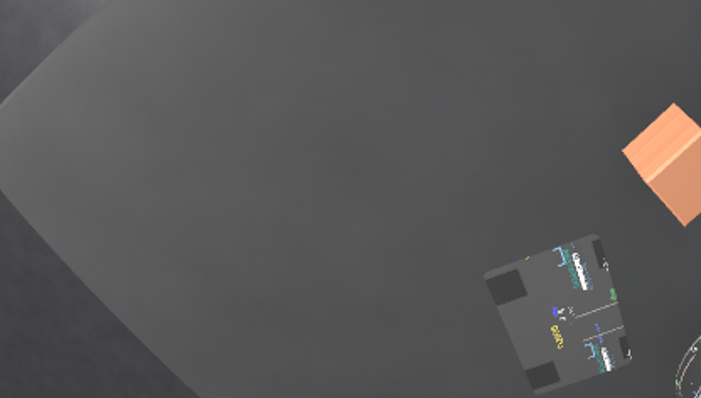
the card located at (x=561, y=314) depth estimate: 0.27 m.
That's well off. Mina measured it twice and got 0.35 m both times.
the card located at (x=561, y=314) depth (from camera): 0.35 m.
